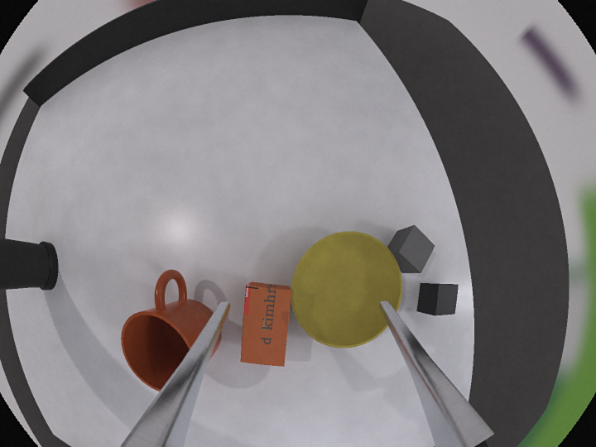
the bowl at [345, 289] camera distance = 24 centimeters
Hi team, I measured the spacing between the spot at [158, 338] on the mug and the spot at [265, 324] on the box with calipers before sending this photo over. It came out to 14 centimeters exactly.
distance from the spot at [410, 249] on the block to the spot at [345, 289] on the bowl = 9 centimeters
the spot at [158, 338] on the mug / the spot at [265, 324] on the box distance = 14 centimeters
